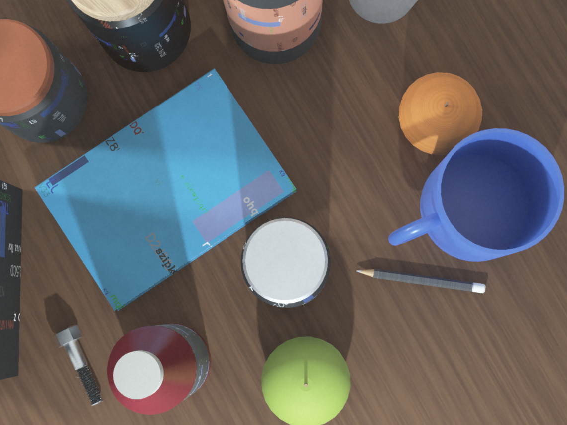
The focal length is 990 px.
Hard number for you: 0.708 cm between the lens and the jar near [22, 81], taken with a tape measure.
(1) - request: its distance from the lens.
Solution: Roughly 0.708m. The 0.708 cm figure must have the wrong number or unit.
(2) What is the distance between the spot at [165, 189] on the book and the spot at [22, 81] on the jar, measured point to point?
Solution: approx. 0.149m
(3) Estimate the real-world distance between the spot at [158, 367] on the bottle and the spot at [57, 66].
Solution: approx. 0.243m
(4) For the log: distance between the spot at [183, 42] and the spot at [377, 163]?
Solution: approx. 0.186m
